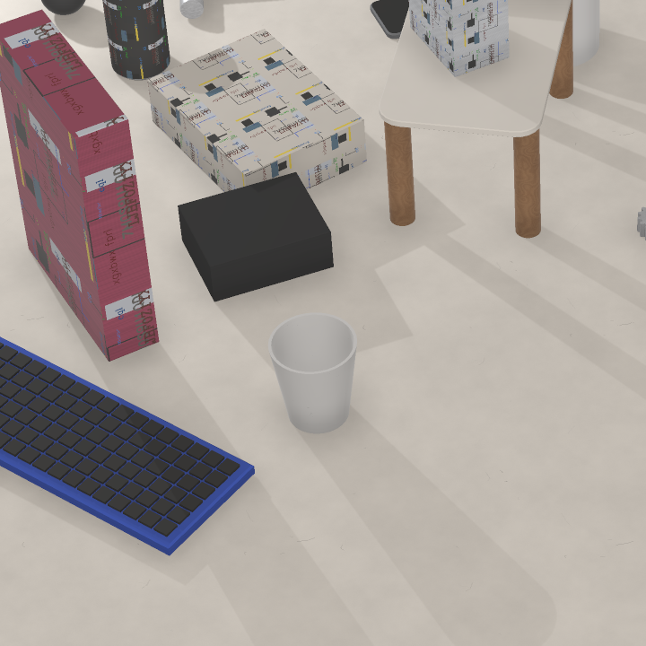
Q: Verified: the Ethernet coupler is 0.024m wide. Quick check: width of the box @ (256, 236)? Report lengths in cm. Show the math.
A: Depth ≈ 305.9 cm
Opposite edges: (190, 255), (321, 216)
Size in the image = √((321 − 190)² + (255 − 216)²) = 137 px
Focal length ≈ 2950 px
Physical size = depth × size in the image ÷ focal length = 305.9 × 137 ÷ 2950 = 14.2 cm
